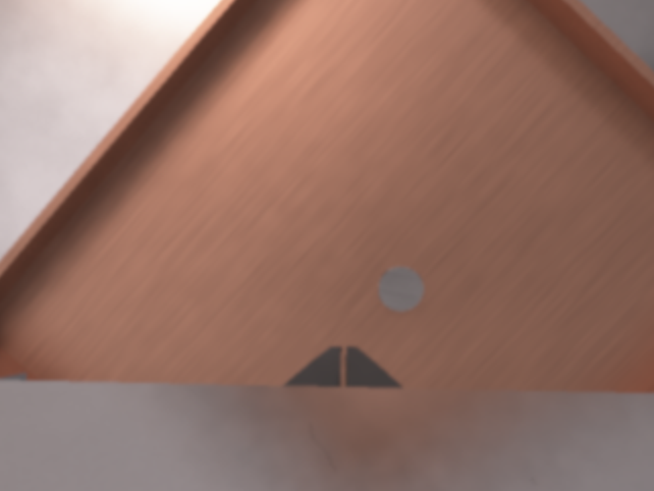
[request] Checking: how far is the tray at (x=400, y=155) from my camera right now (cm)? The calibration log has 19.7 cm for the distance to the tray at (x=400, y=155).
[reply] 19.7 cm
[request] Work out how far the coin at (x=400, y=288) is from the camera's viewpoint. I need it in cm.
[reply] 20.3 cm
